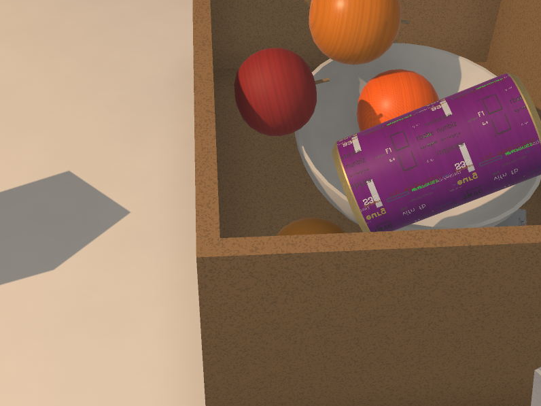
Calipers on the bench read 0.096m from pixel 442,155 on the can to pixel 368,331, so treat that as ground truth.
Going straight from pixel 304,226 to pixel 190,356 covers 0.104m.
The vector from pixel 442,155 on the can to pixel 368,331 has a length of 0.096m.
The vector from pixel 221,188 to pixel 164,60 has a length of 0.165m.
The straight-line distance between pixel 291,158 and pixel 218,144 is 0.057m.
